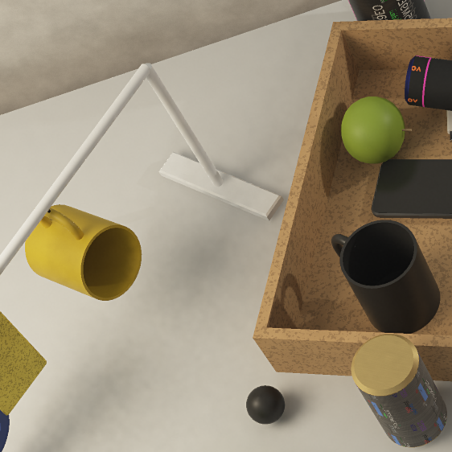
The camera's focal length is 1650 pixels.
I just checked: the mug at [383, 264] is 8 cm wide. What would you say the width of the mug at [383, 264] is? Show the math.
Physical size = 8.0 cm (as stated)
No estimate is needed, so the answer is 8.0 cm.
